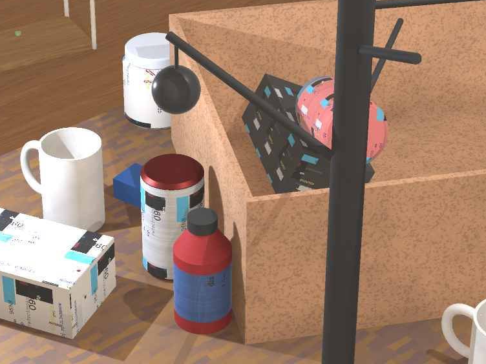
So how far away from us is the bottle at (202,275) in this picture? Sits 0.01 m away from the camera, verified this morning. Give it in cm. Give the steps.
0.01 m can't be right, so I'll go by the picture.
Actual size ≈ 5.7 cm
Endpoints: (173, 271), (231, 271)
Size in pixels = 231 - 173 = 58 px
Focal length ≈ 1470 px
Depth = focal length · actual size / size in pixels = 1470 · 5.7 / 58 = 144.5 cm
